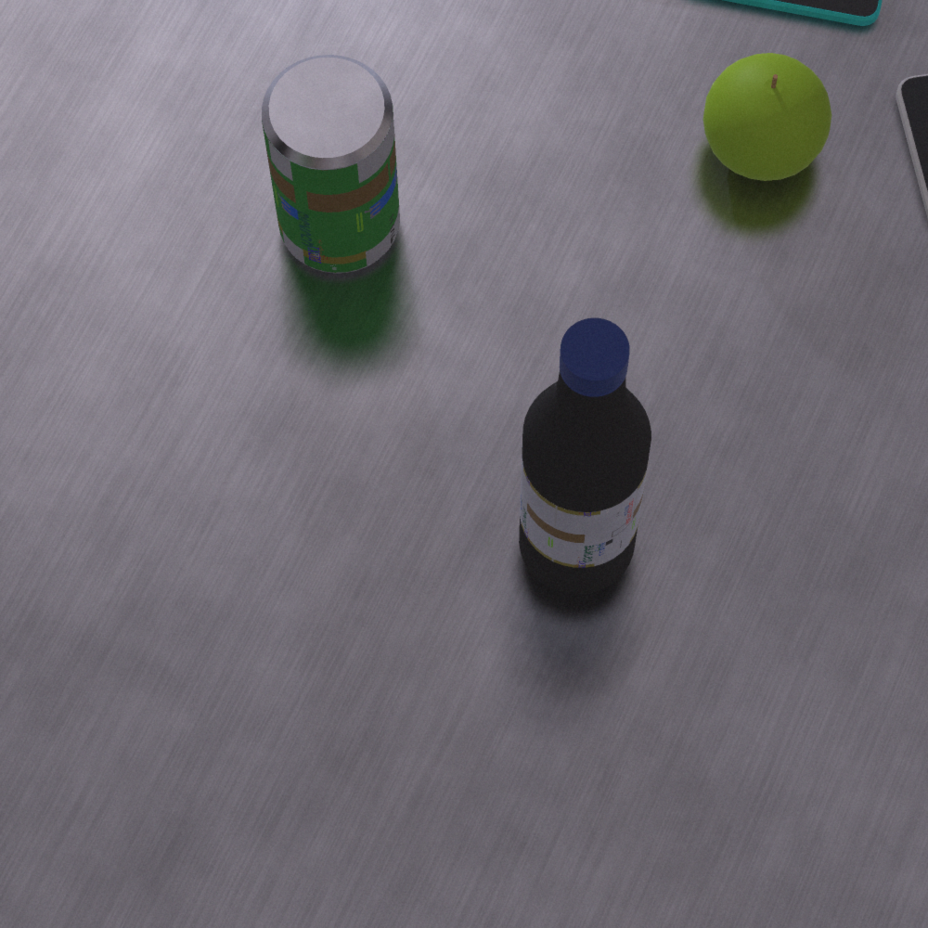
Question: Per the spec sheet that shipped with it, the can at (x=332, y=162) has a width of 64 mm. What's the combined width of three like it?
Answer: 192 mm

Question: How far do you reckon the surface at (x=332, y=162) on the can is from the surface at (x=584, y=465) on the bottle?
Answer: 217 mm

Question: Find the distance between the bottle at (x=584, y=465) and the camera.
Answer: 1145 mm

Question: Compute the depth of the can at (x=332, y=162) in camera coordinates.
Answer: 1247 mm

